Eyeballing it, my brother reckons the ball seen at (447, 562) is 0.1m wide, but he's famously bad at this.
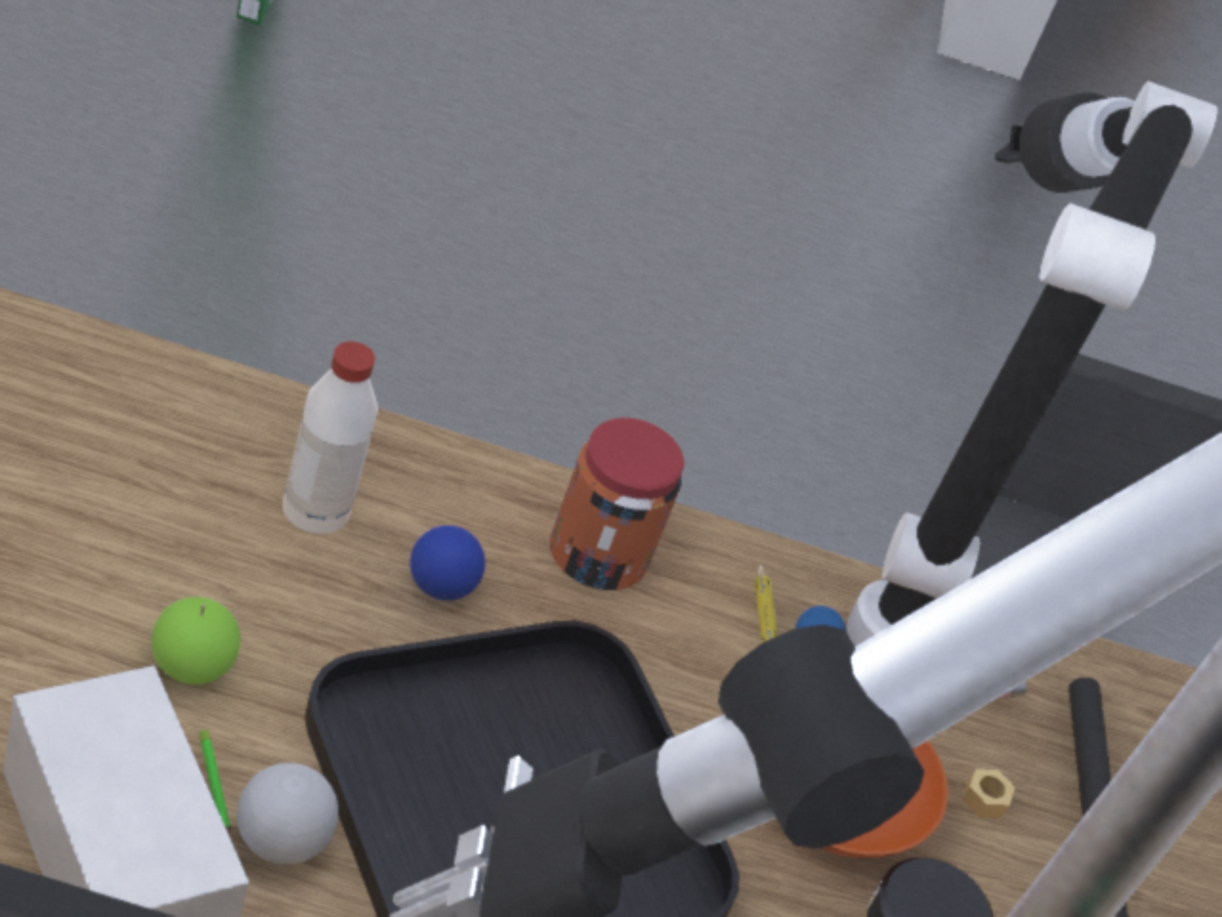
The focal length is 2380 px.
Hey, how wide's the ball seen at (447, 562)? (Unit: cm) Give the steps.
Depth ≈ 176.2 cm
Endpoints: (411, 563), (484, 563)
Span in the image = 484 - 411 = 73 px
True span = depth × span in the image / focal length = 176.2 × 73 / 2380 = 5.4 cm
